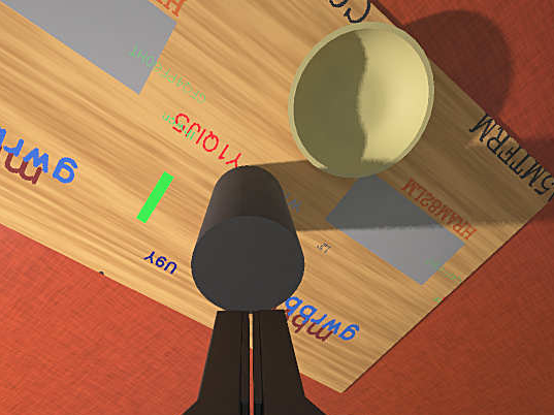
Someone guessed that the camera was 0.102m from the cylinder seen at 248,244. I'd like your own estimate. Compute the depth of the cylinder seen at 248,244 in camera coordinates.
0.129m
